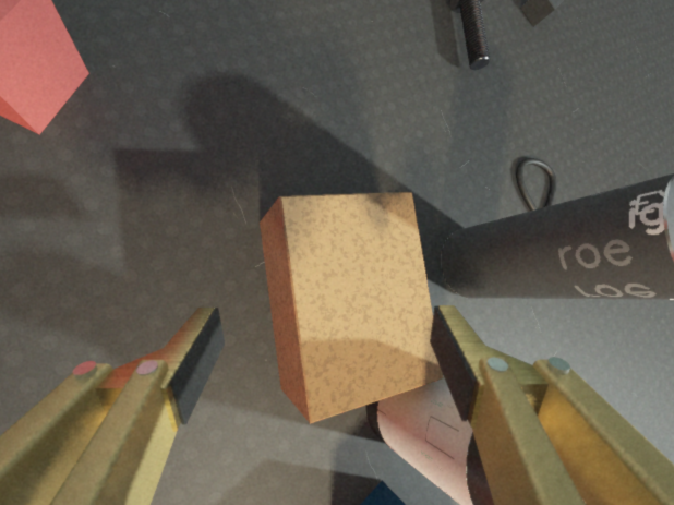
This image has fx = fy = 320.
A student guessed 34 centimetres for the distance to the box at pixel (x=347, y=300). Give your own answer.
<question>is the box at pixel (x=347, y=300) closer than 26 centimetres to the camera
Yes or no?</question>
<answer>yes</answer>
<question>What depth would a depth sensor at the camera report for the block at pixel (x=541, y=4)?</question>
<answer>30.5 centimetres</answer>
